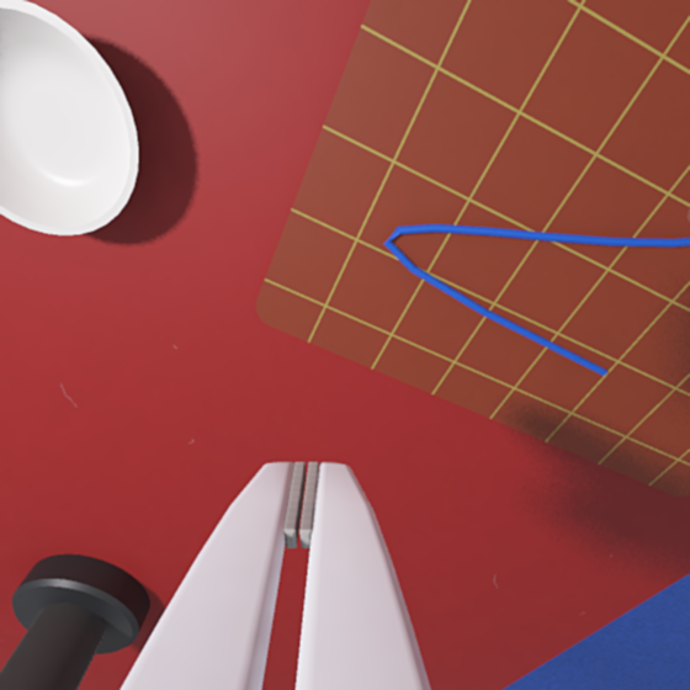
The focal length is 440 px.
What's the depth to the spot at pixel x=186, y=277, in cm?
20.4
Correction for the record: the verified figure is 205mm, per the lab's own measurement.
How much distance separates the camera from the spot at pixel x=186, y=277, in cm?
20.5
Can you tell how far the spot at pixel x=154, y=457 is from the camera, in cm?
26.2
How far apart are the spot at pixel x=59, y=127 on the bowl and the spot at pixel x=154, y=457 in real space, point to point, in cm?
17.6
